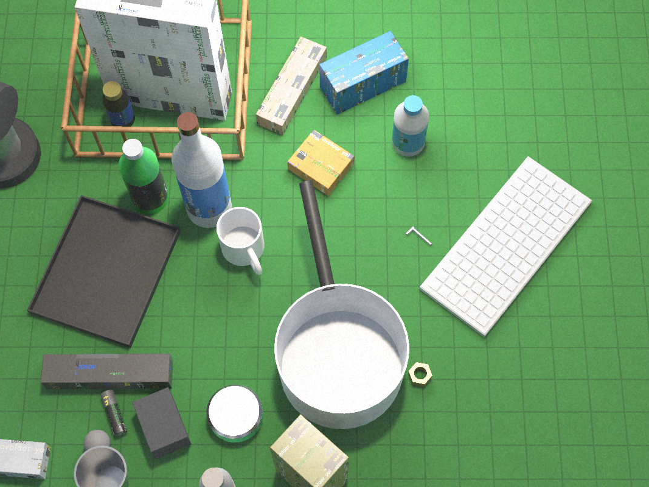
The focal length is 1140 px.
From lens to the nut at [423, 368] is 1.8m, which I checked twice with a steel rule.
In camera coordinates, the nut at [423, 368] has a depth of 1.8m.
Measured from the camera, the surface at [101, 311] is 1.85m away.
